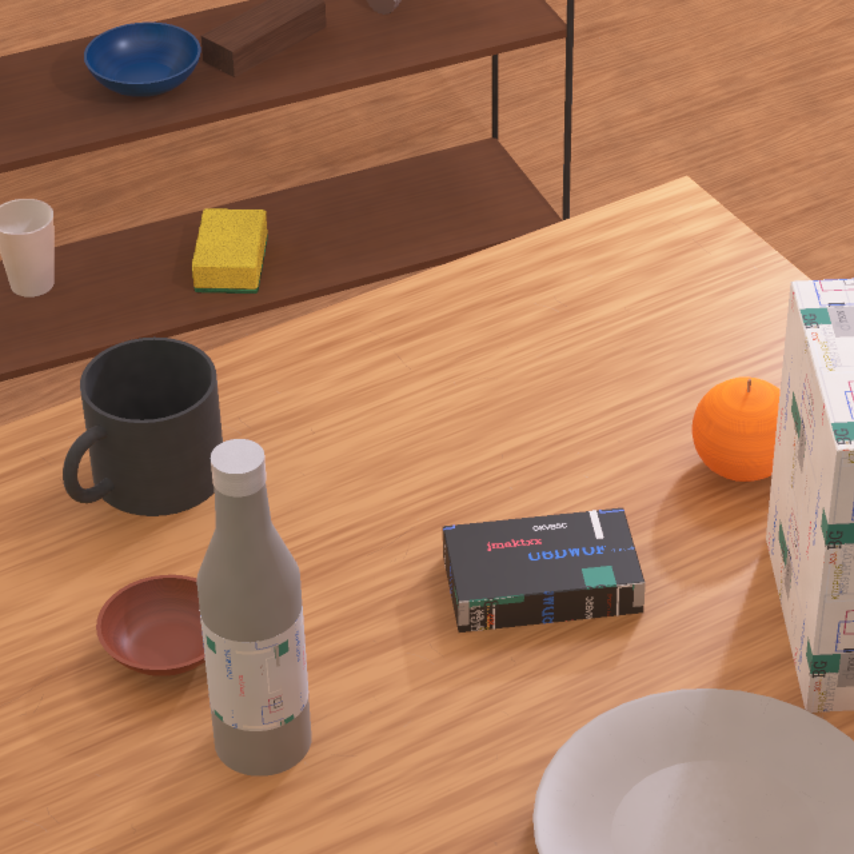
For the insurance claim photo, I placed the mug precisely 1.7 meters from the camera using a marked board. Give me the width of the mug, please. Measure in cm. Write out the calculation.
Distance = 170.0 cm (as stated)
Endpoints: (84, 415), (221, 437)
Apparent span = sqrt((221 - 84)^2 + (437 - 415)^2) = 139 px
Focal length: about 2510 px
Actual span = distance * apparent span / focal length = 170.0 * 139 / 2510 = 9.4 cm
